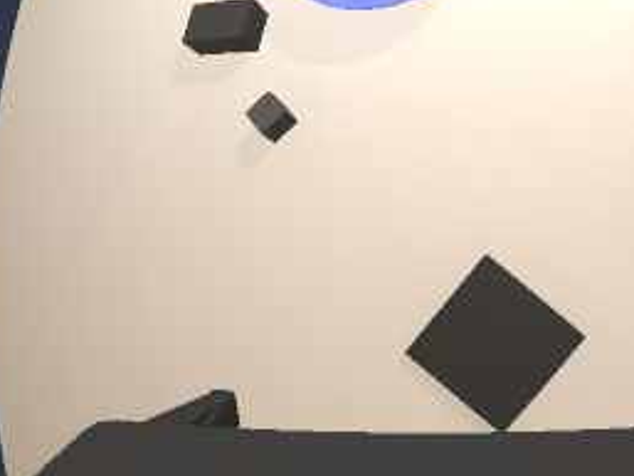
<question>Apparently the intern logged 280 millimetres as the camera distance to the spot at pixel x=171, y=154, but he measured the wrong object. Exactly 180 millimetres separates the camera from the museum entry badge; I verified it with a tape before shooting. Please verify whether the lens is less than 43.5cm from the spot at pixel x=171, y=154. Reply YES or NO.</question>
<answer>NO</answer>
